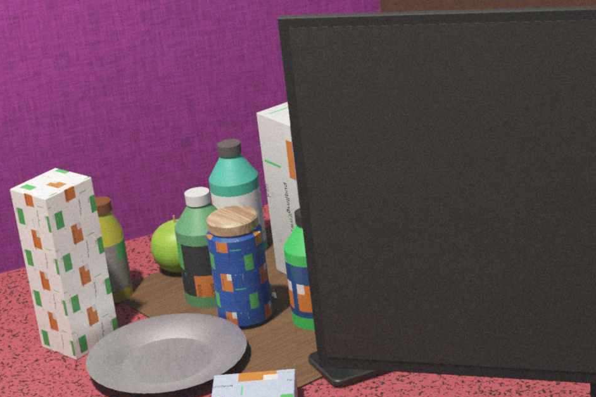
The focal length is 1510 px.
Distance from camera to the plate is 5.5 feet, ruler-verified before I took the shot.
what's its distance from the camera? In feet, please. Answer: 5.5 feet.
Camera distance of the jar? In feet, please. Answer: 5.5 feet.
